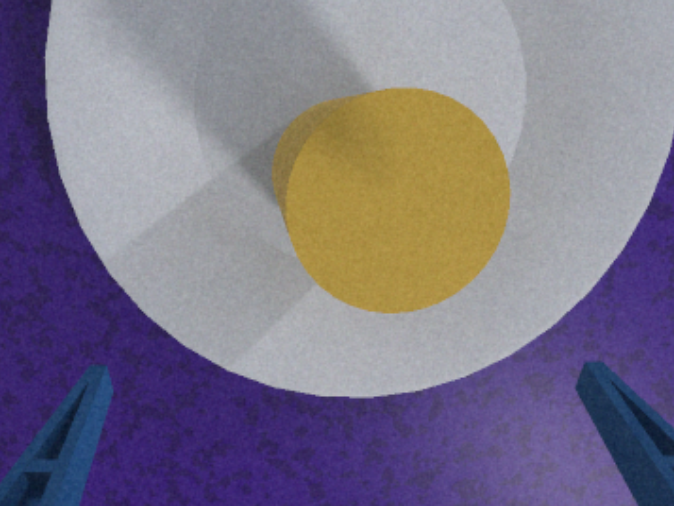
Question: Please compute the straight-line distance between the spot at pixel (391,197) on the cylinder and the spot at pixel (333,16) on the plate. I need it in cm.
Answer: Taking depth into account, the spot at pixel (391,197) on the cylinder and the spot at pixel (333,16) on the plate are 8.9 cm apart.

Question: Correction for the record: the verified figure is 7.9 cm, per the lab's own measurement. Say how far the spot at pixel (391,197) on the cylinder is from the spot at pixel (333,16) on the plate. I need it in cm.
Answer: Measured point to point, the spot at pixel (391,197) on the cylinder and the spot at pixel (333,16) on the plate are 7.9 cm apart.

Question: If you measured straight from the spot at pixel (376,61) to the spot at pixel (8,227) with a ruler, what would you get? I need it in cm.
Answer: The segment joining the spot at pixel (376,61) and the spot at pixel (8,227) has a length of 12.1 cm.

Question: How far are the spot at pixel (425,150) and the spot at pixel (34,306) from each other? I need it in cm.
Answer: The segment joining the spot at pixel (425,150) and the spot at pixel (34,306) has a length of 13.4 cm.

